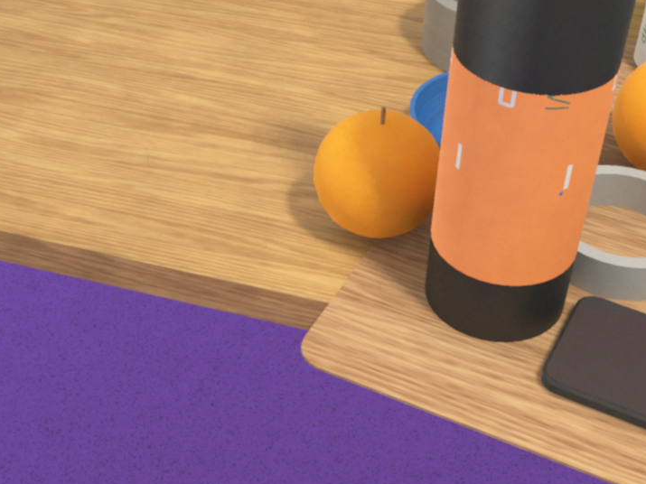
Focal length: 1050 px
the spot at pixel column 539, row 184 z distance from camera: 48 cm
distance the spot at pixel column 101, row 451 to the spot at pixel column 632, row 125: 113 cm
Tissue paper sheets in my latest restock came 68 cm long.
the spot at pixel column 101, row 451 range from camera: 156 cm
